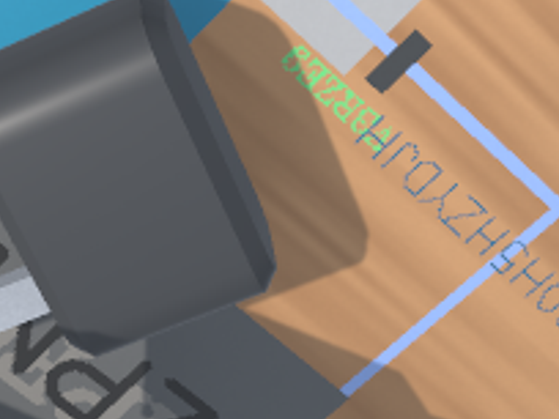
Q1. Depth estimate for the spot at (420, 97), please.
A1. About 0.201 m.

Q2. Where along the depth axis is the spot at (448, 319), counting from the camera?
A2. About 0.217 m.

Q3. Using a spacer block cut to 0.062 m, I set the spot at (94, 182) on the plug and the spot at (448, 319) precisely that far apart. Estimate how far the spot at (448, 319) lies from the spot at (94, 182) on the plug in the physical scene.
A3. 0.062 m.

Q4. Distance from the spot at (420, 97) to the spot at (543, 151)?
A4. About 0.019 m.

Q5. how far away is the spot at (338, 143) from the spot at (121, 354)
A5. About 0.043 m.

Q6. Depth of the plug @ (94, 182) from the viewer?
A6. About 0.164 m.

